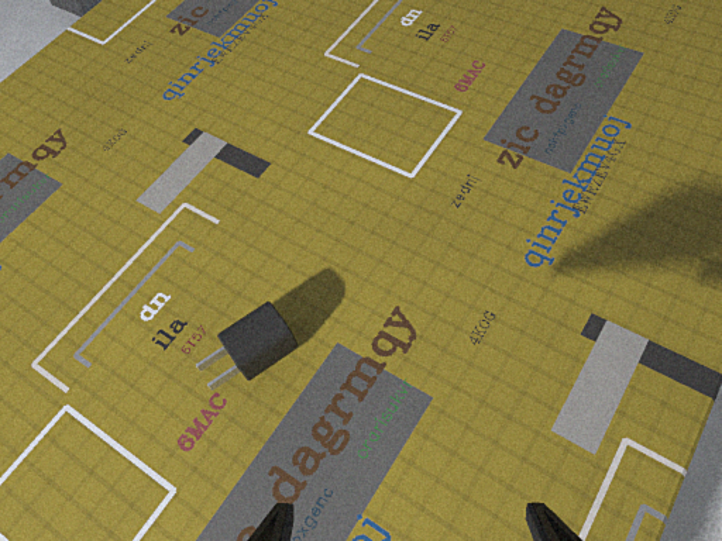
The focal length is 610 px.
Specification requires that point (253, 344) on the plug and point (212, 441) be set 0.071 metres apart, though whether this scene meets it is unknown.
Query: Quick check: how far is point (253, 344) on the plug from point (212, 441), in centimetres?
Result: 5.3 cm.
